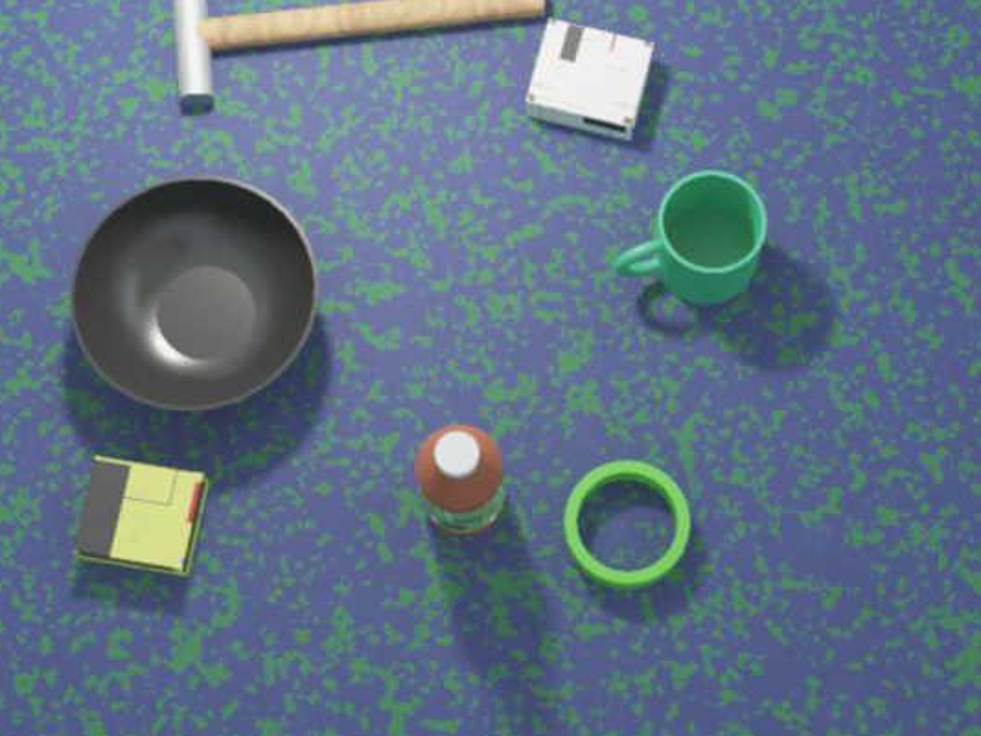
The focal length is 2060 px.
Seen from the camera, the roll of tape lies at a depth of 1.55 metres.
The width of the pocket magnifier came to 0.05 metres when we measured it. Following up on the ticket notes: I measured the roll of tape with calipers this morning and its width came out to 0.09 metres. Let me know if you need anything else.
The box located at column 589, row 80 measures 0.08 metres across.
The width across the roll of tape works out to 0.09 metres.
